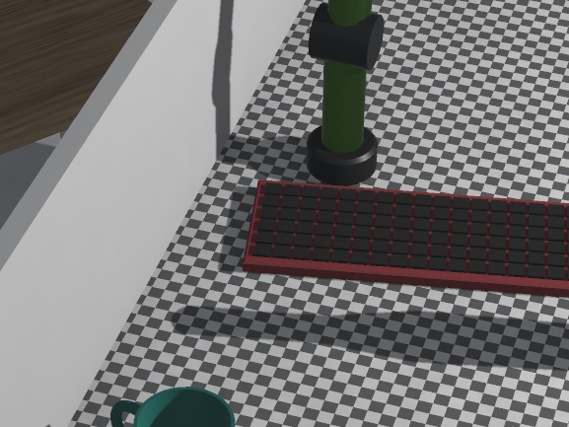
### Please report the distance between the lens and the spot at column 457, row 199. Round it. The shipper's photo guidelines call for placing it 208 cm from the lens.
193 cm

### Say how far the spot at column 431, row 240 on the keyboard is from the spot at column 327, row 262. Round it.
11 cm

